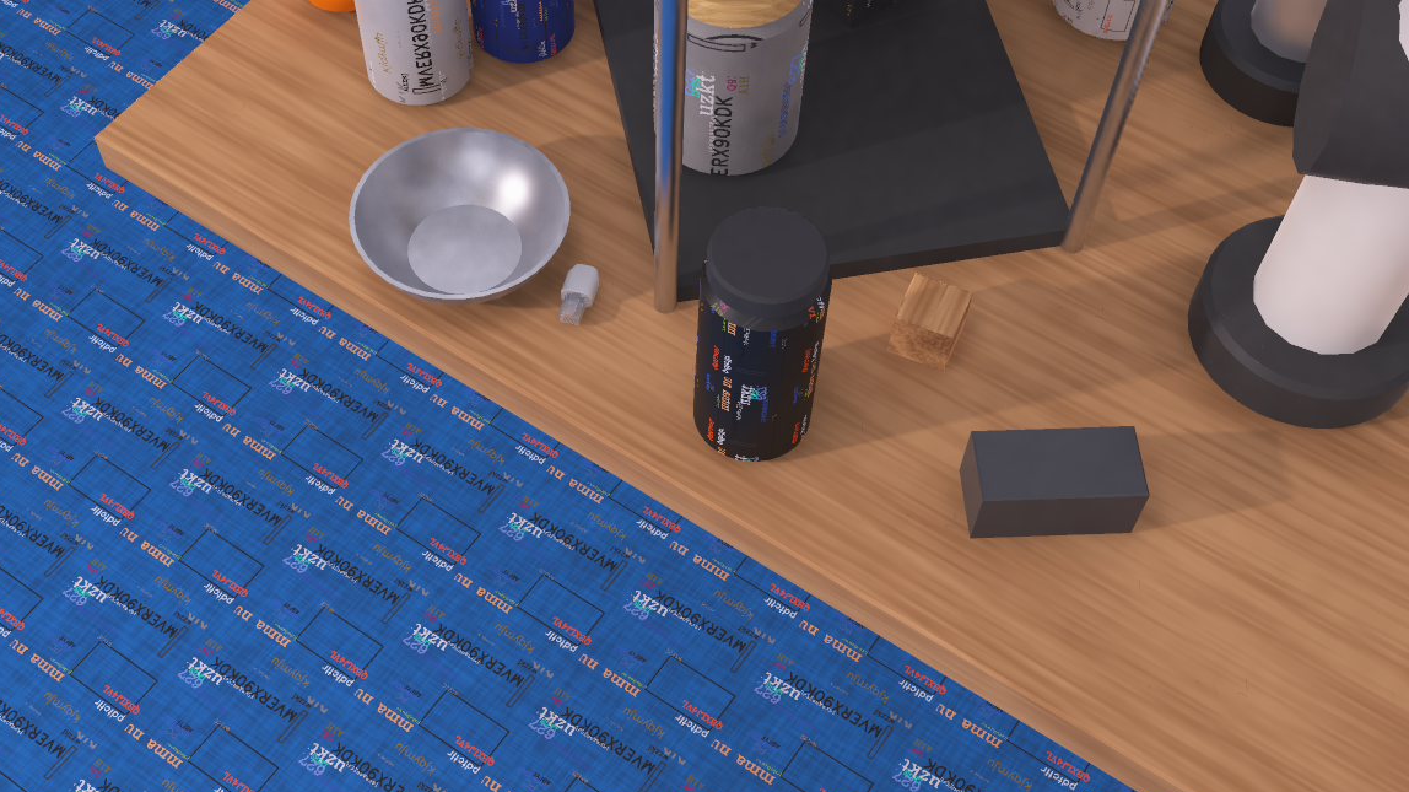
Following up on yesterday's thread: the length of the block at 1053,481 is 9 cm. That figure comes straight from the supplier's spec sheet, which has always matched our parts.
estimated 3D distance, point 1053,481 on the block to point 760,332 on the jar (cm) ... 17
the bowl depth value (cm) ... 100
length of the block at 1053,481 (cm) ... 9
